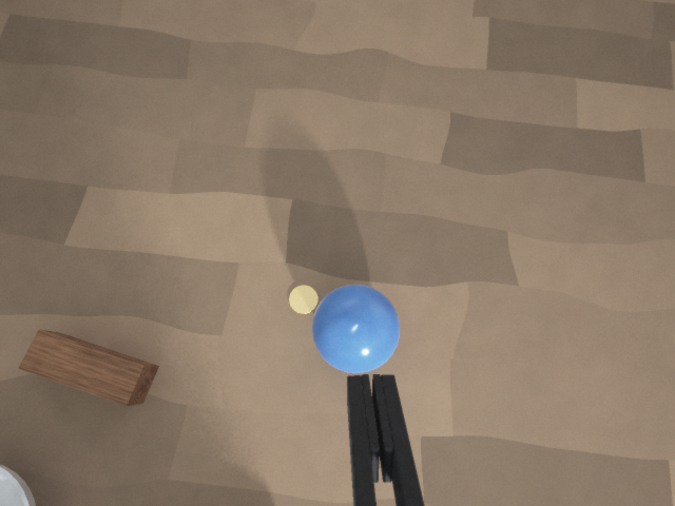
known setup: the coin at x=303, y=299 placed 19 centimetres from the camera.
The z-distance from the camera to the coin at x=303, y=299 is 19 centimetres.
